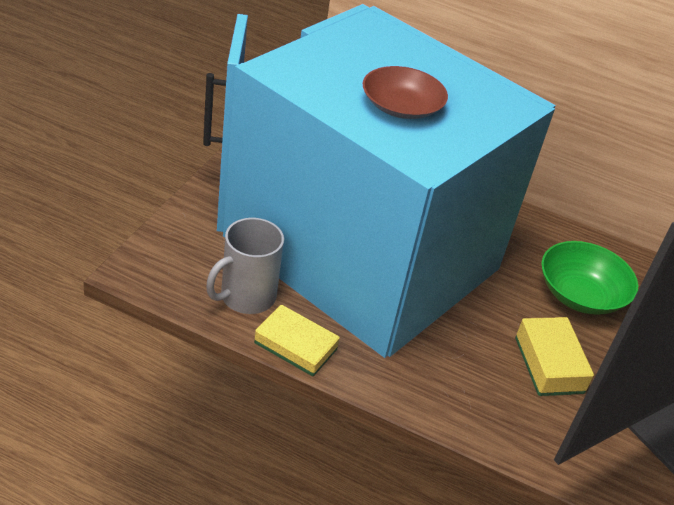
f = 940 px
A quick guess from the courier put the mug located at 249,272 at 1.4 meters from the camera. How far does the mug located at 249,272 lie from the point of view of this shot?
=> 1.21 meters
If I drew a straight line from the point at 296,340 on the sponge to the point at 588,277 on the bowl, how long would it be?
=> 0.48 meters
